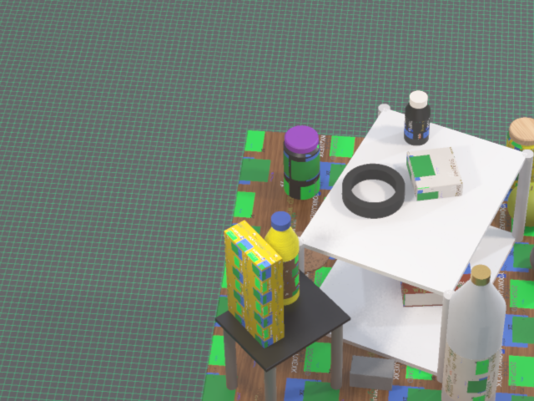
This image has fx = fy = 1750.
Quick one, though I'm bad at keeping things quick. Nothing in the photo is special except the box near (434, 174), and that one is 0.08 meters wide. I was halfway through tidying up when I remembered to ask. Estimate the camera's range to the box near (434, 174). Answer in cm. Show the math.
Actual size = 8.0 cm (from the question)
Edges: (409, 176), (458, 170)
Apparent size = √((458 − 409)² + (176 − 170)²) = 49 px
Distance from the camera = focal length × actual size ÷ apparent size = 1750 × 8.0 ÷ 49 = 285.7 cm
